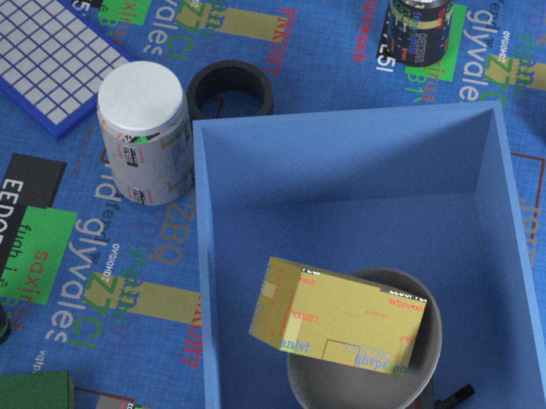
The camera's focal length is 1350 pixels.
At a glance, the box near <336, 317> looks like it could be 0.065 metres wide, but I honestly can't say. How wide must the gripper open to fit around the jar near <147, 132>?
Probably around 0.087 metres.
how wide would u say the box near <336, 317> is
Close to 0.075 metres.
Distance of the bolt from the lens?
It's roughly 1.325 metres from the lens.
